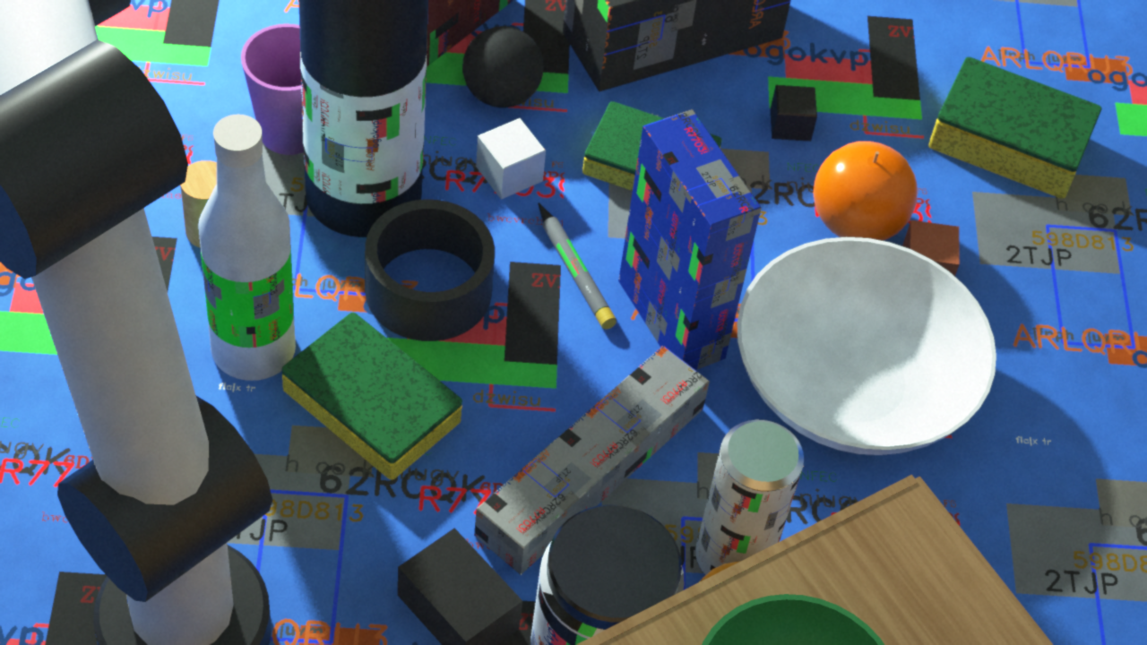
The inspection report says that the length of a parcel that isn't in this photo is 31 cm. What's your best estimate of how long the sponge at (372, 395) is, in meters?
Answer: 0.11
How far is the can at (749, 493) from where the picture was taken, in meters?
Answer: 1.33
